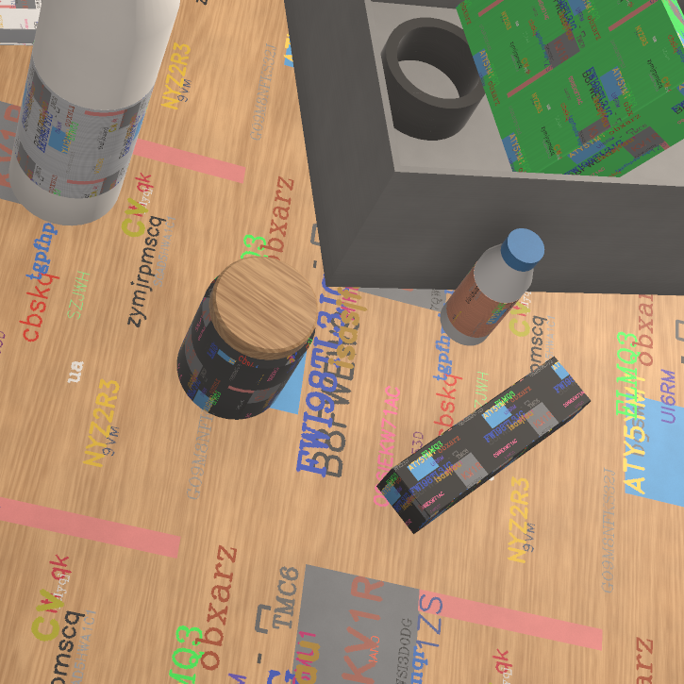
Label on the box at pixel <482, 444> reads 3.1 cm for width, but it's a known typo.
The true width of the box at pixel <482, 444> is 4.7 cm.
